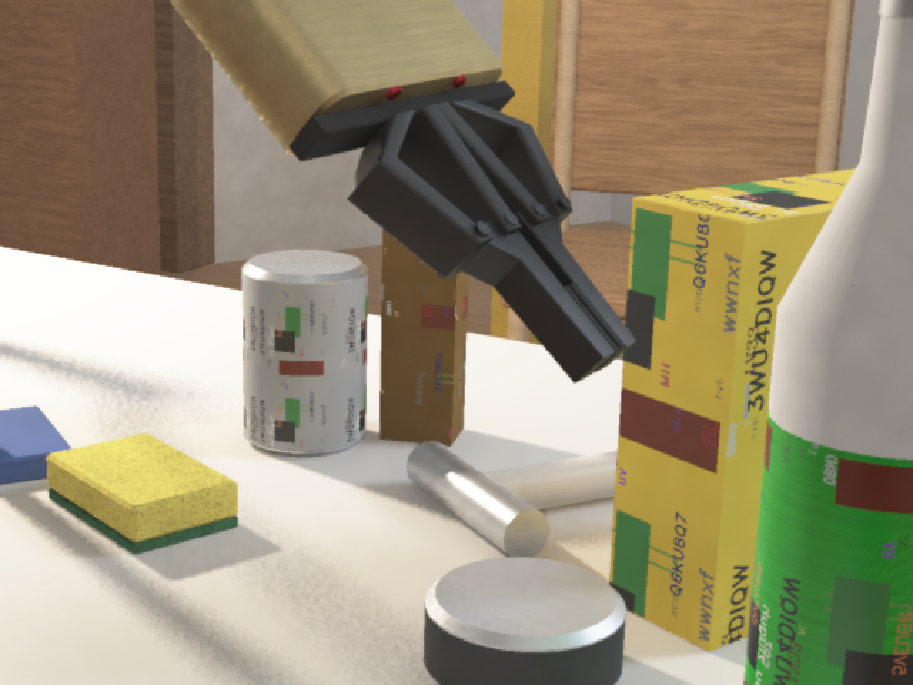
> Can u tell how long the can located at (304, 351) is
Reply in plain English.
The span of the can located at (304, 351) along its longest direction is 12.3 cm.
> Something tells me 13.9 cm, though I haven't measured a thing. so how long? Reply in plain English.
The longest visible dimension of the can located at (304, 351) is 12.3 cm.
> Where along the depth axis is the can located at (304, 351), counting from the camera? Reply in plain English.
In camera coordinates, the can located at (304, 351) has a depth of 87.4 cm.
